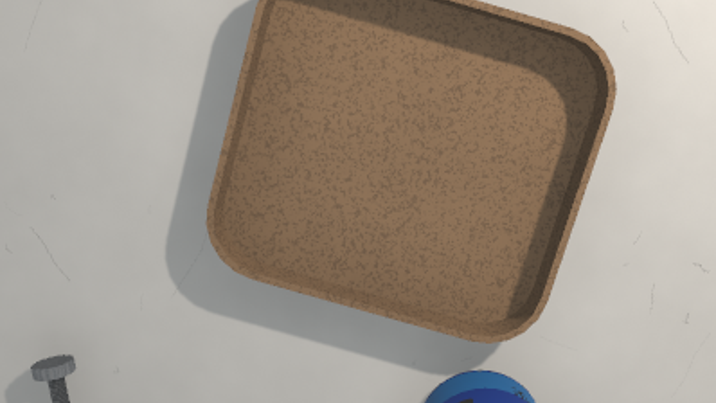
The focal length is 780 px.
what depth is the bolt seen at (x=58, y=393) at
18.1 inches
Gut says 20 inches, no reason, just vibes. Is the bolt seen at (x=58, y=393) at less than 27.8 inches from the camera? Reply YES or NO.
YES
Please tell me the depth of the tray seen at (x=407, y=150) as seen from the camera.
17.4 inches
